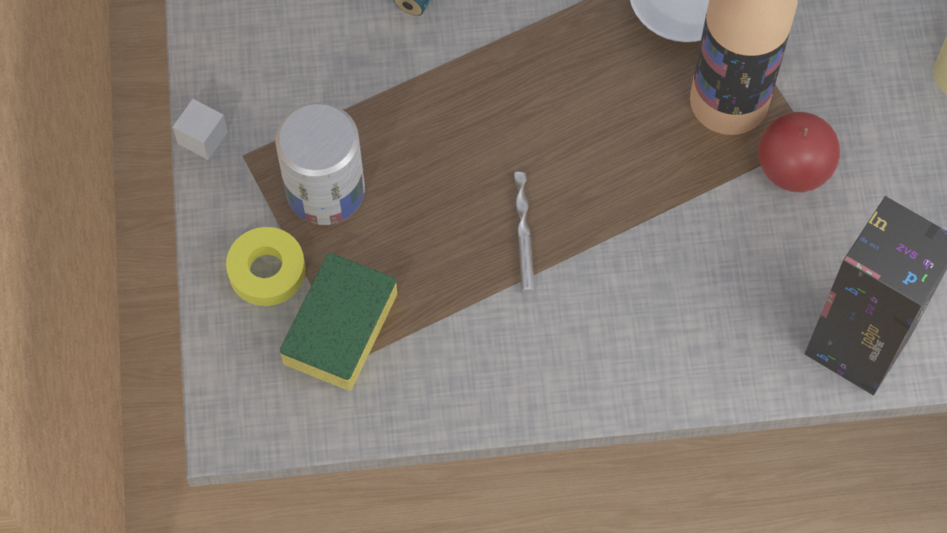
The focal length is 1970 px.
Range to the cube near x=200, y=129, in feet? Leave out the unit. 6
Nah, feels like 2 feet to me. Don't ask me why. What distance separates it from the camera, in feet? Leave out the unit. 6
